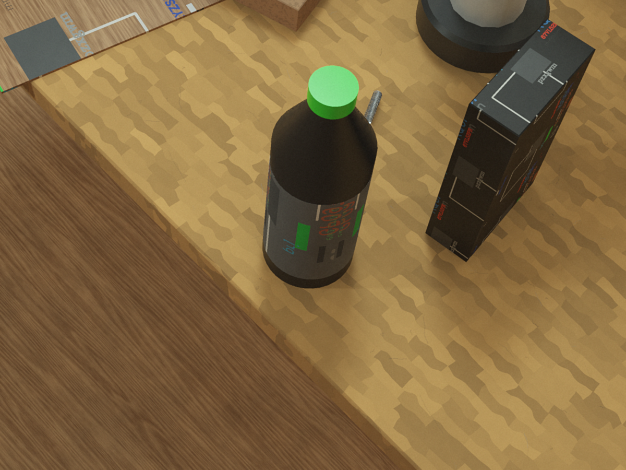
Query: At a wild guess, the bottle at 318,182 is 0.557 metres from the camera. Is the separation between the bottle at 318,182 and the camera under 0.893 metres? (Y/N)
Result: Y.
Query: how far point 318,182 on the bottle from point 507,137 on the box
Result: Approx. 0.122 metres.
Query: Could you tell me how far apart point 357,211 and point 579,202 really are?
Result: Approx. 0.221 metres.
